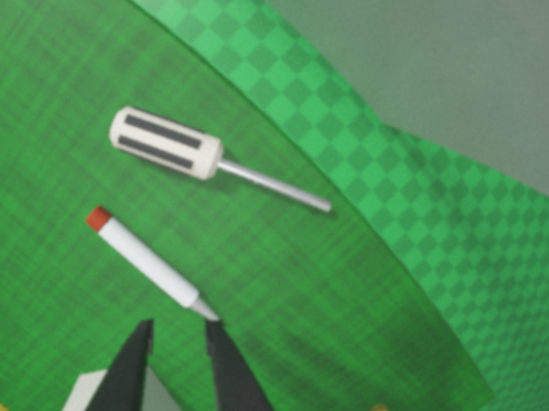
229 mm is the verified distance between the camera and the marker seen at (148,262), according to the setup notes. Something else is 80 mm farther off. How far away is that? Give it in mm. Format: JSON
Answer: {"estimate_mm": 309}
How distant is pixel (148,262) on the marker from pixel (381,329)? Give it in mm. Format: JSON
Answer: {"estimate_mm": 191}
